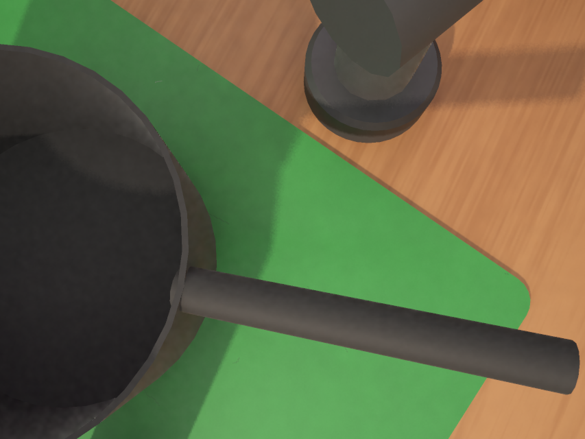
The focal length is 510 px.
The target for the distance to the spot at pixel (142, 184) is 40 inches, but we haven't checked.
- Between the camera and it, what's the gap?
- 13.8 inches
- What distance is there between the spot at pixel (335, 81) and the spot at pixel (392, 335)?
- 7.3 inches
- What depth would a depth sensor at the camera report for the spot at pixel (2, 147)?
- 13.7 inches
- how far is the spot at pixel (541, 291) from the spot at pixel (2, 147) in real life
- 15.1 inches
